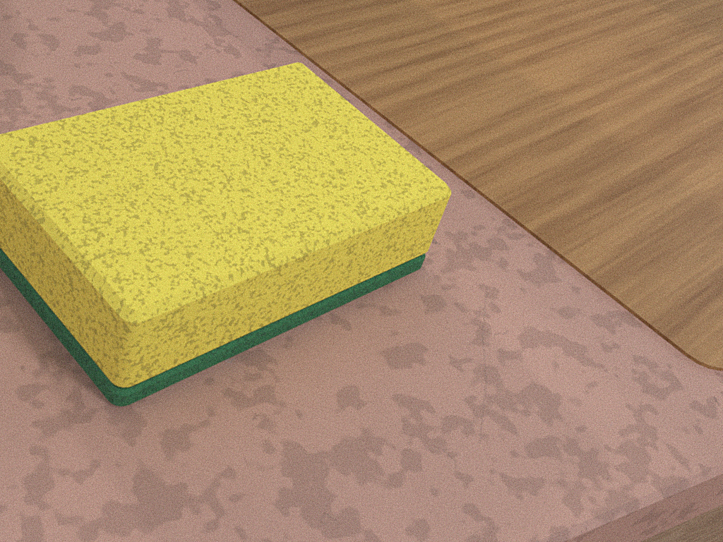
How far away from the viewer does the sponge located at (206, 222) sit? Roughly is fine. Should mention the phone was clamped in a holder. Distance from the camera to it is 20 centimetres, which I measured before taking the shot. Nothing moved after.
20 centimetres
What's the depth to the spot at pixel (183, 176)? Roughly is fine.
roughly 21 centimetres
